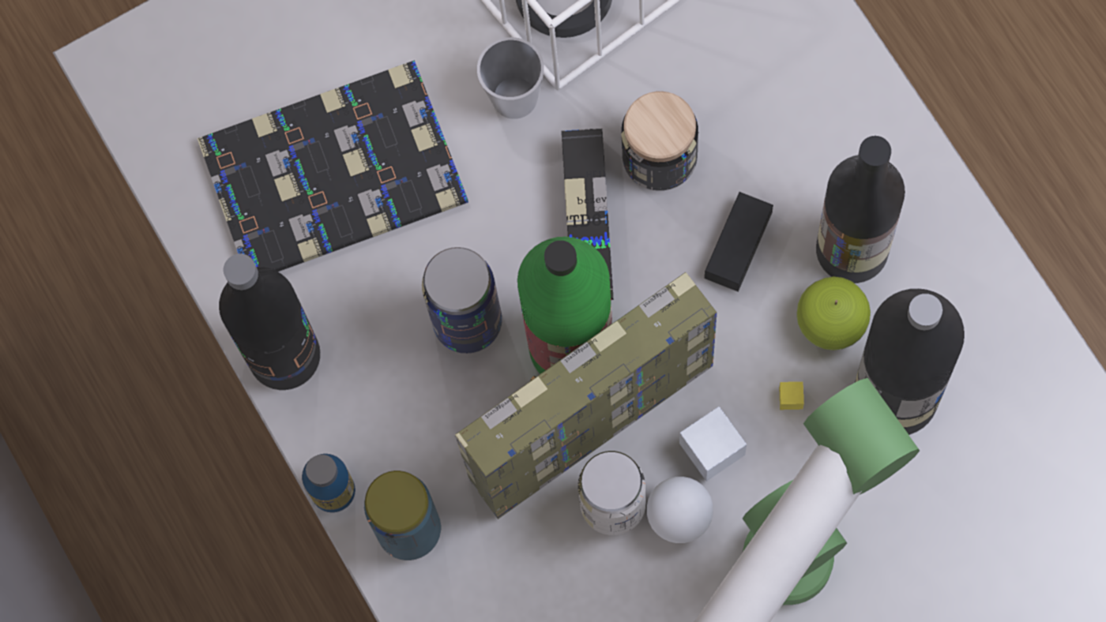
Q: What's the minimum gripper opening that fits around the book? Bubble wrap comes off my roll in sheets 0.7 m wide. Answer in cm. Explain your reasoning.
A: Depth: about 274.7 cm
Edge pixels: (306, 98), (358, 242)
Span in pixels = sqrt((358 - 306)^2 + (242 - 98)^2) = 153 px
Focal length: about 2600 px
Actual span = depth * span in pixels / focal length = 274.7 * 153 / 2600 = 16.2 cm
